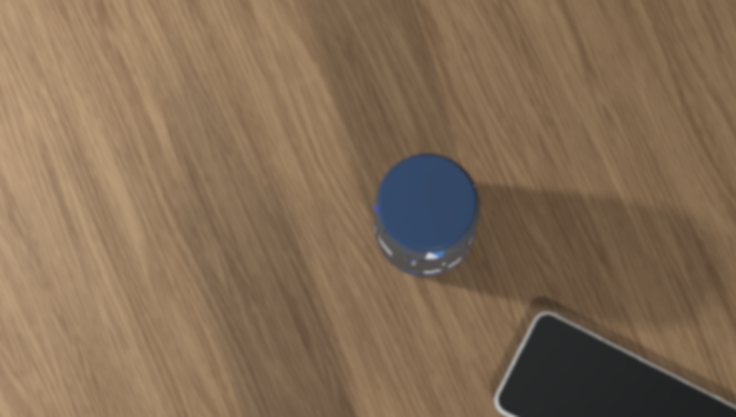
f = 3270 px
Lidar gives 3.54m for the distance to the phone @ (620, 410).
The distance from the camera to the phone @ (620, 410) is 3.54m.
